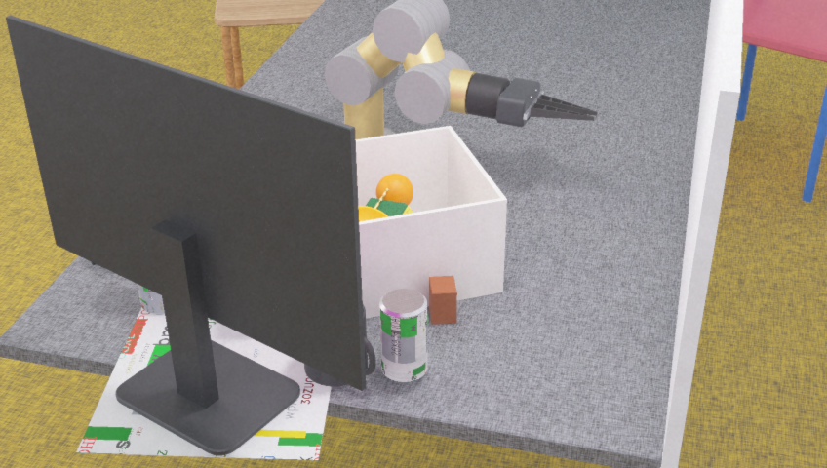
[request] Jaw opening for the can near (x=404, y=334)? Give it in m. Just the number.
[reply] 0.06
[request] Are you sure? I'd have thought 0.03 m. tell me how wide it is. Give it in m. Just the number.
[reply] 0.06
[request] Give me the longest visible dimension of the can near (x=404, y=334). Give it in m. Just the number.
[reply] 0.13
